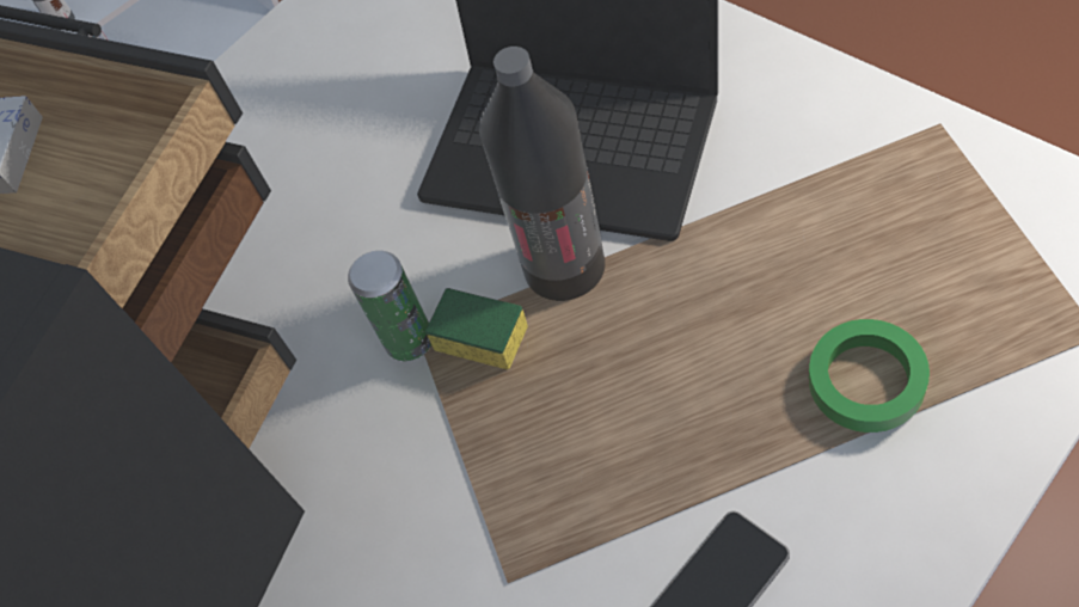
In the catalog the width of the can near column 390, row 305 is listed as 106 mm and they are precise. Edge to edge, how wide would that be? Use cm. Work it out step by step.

Actual span ≈ 10.6 cm (your figure)
So the width is 10.6 cm.
